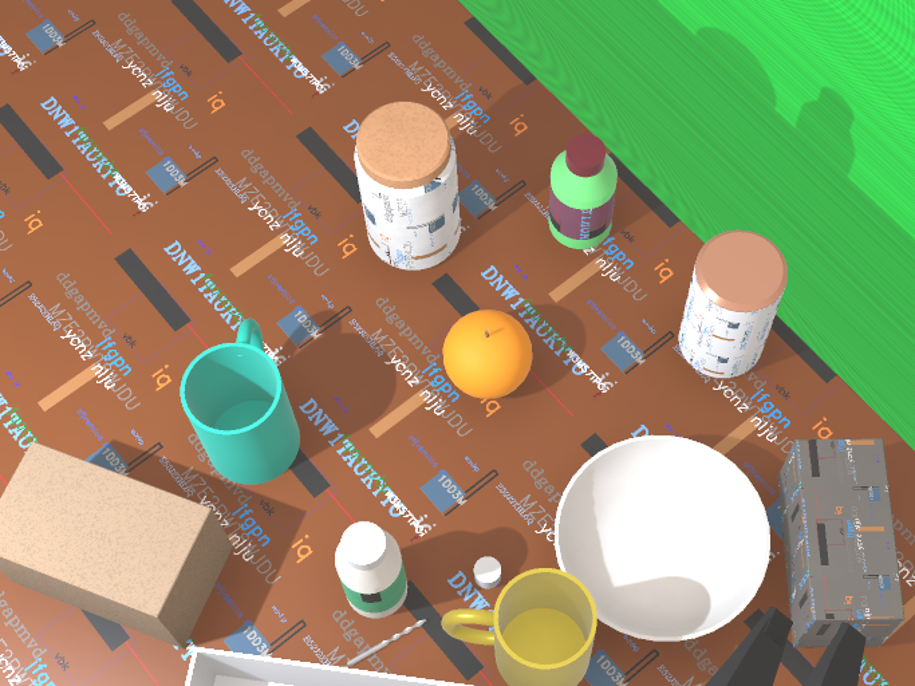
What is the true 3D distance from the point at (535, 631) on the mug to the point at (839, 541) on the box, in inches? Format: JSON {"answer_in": 8.8}
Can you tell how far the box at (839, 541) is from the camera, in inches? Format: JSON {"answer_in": 40.1}
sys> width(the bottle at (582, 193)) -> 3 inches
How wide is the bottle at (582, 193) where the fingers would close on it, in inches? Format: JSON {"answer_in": 3}
